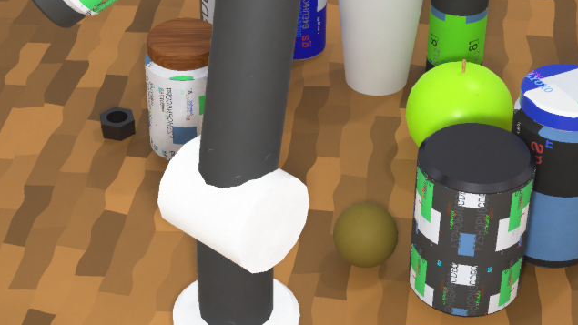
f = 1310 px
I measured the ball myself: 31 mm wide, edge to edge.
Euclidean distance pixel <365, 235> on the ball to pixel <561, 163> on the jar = 98 mm
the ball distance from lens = 634 mm
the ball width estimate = 31 mm
